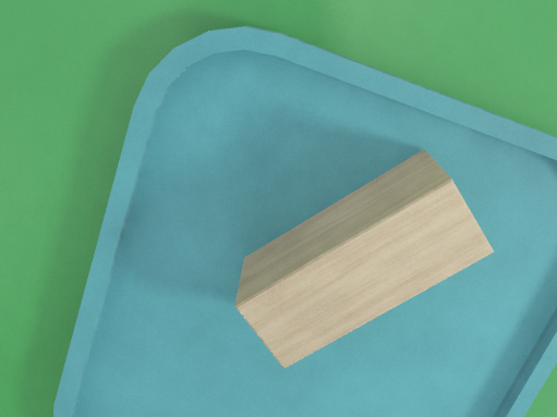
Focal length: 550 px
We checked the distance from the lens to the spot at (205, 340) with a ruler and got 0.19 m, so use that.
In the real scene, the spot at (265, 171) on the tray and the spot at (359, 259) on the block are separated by 0.043 m, point to point.
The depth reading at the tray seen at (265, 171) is 0.169 m.
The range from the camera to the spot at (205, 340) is 0.19 m.
